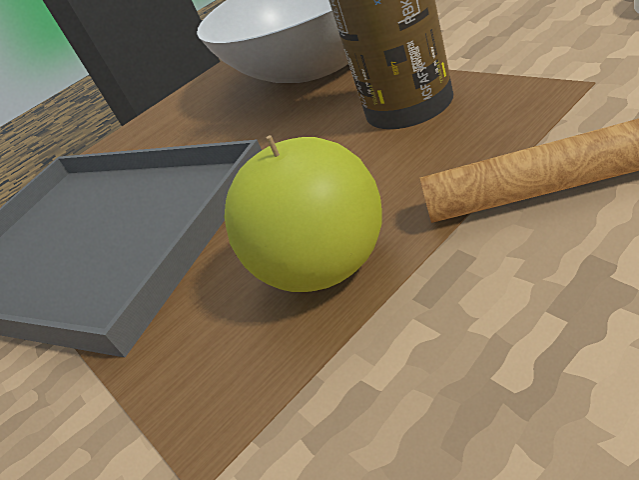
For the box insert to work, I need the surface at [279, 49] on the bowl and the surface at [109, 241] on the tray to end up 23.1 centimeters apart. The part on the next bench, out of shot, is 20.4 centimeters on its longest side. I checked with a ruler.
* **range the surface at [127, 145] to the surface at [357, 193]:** 35.3 centimeters.
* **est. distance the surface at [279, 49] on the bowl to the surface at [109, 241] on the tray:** 19.7 centimeters.
